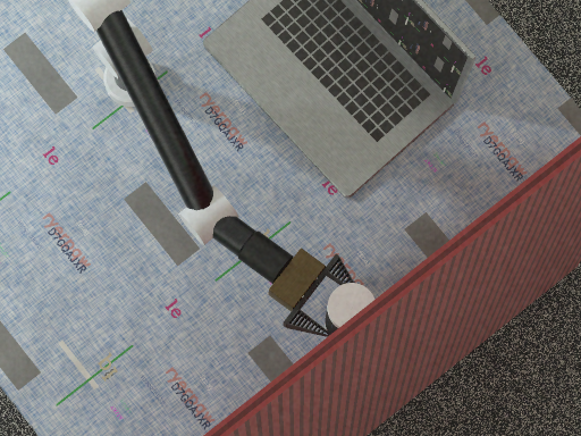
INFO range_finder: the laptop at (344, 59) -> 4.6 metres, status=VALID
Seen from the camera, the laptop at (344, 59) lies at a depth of 4.6 metres.
